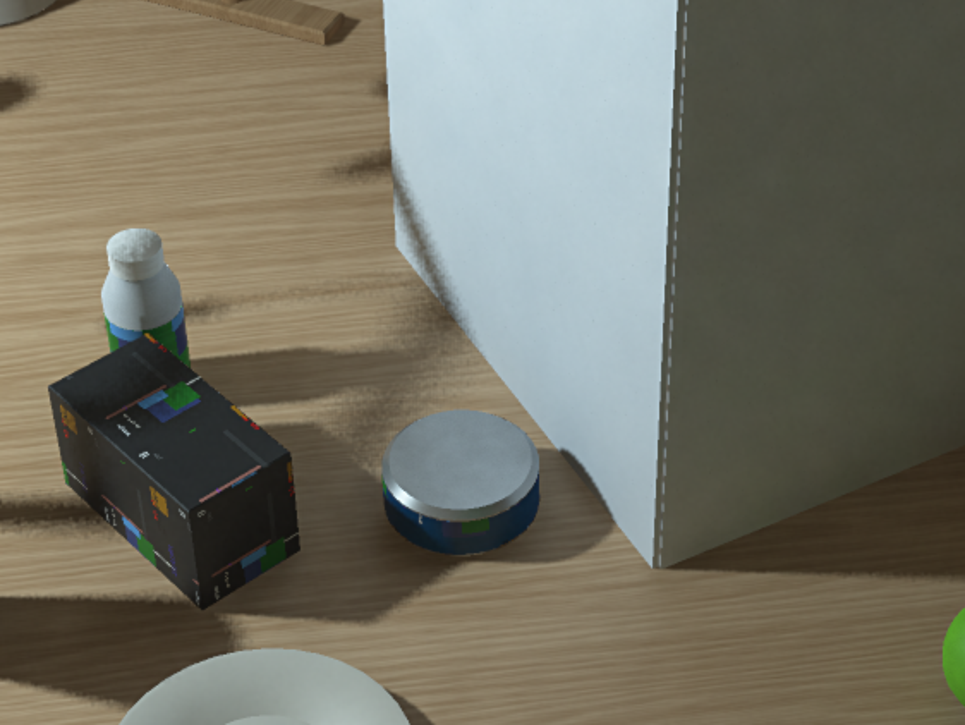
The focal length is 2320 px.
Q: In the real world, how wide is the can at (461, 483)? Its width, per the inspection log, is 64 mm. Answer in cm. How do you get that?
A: Actual span = 6.4 cm (given)
No estimate is needed, so the answer is 6.4 cm.
